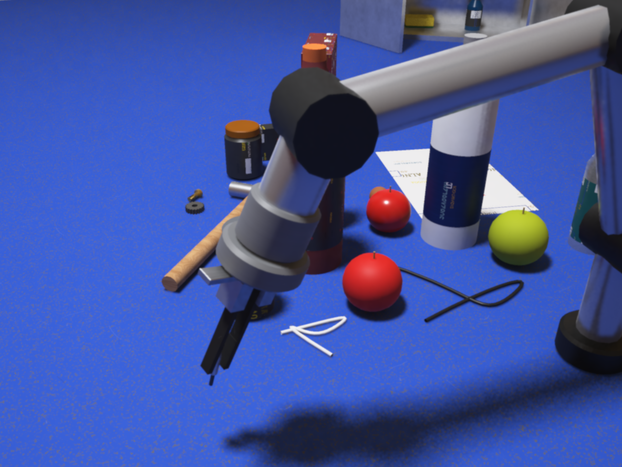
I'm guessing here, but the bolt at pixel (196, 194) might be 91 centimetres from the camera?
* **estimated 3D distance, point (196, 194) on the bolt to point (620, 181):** 70 centimetres.
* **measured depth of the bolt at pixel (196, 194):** 108 centimetres.
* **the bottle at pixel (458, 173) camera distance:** 88 centimetres.
